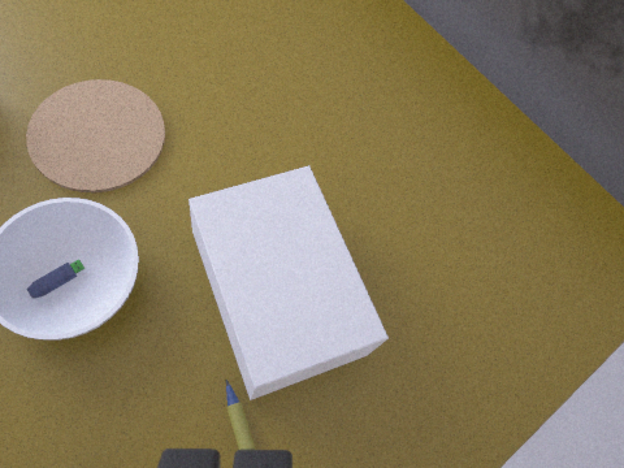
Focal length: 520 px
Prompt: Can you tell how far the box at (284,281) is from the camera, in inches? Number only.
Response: 12.7

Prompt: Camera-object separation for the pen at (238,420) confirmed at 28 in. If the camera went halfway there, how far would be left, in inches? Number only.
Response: 14

